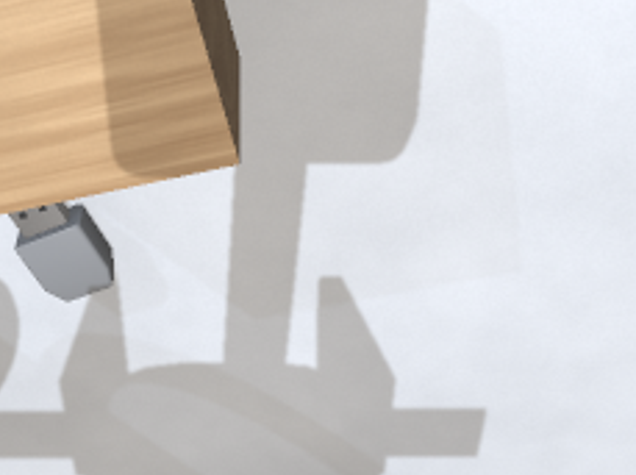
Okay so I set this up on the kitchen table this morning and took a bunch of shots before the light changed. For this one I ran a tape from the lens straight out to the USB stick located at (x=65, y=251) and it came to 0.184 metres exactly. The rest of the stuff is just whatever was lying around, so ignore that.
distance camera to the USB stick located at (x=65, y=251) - 0.184 metres
